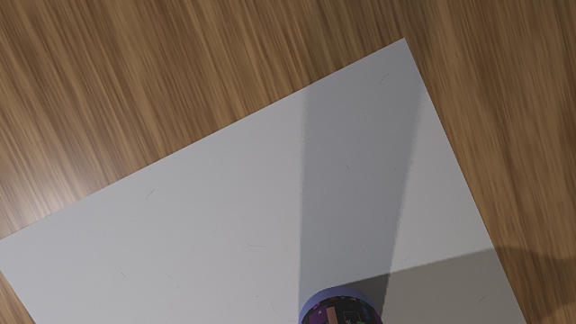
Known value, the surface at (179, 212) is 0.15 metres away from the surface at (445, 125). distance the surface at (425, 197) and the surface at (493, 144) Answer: Around 0.045 metres
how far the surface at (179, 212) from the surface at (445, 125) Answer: 0.15 metres
